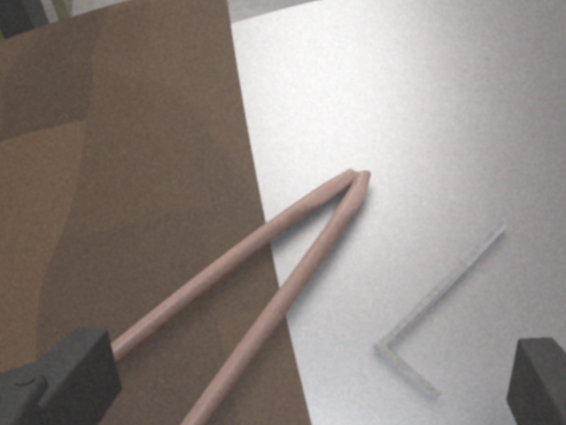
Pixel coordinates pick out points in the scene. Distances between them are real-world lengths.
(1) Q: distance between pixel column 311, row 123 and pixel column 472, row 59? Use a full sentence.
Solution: Measured in 3D, the distance from pixel column 311, row 123 to pixel column 472, row 59 is 8.3 cm.
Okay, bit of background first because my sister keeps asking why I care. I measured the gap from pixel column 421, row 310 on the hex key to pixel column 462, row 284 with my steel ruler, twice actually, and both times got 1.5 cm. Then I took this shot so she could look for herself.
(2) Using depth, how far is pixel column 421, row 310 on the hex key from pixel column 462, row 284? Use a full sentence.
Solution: The direct distance between pixel column 421, row 310 on the hex key and pixel column 462, row 284 works out to 1.5 cm.
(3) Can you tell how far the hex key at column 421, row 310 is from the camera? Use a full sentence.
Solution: The z-distance from the camera to the hex key at column 421, row 310 is 11.5 cm.
